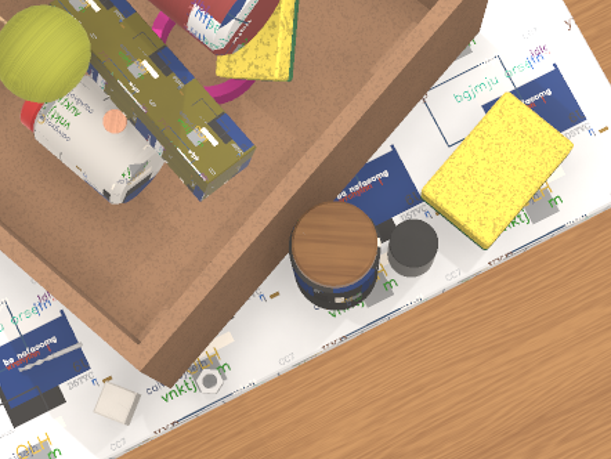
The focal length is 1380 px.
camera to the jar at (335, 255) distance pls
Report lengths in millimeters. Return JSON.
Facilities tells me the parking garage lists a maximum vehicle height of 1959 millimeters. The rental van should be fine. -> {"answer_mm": 1019}
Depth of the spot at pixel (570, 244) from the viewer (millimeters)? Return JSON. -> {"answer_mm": 1912}
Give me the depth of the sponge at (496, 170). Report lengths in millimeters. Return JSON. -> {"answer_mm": 1131}
